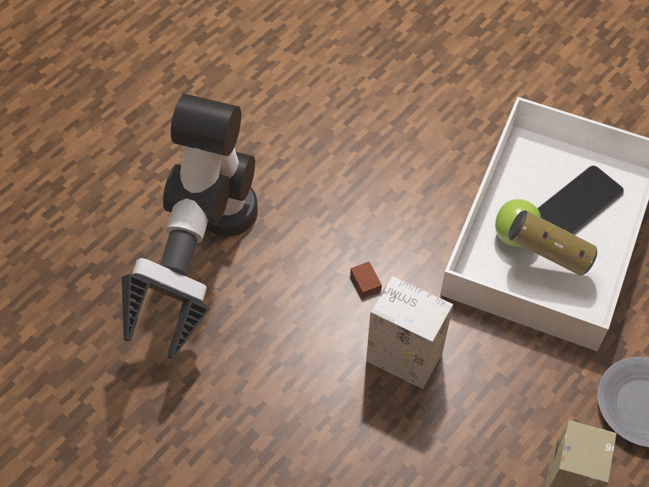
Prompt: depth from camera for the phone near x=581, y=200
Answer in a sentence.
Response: The depth is 5.9 feet.

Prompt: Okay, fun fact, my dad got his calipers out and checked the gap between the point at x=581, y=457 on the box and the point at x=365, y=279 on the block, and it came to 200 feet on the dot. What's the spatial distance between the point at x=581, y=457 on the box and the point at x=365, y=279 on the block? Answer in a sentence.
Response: About 1.5 feet, going by the photo. Is 200 feet a typo?

